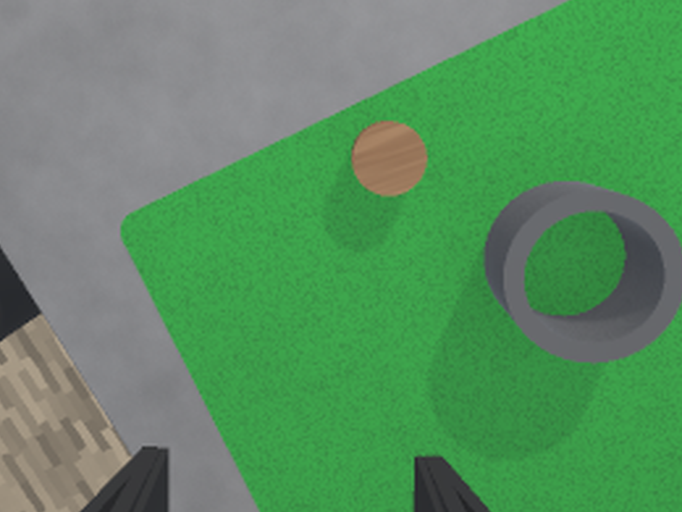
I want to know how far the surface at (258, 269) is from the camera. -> 16.2 in.
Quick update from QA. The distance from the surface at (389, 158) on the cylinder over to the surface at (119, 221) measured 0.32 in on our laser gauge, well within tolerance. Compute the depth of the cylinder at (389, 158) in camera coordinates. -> 14.7 in.
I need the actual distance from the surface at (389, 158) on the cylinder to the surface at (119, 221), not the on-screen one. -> 0.32 in can't be right. It looks like about 7.2 in.
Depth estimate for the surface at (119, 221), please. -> 15.9 in.
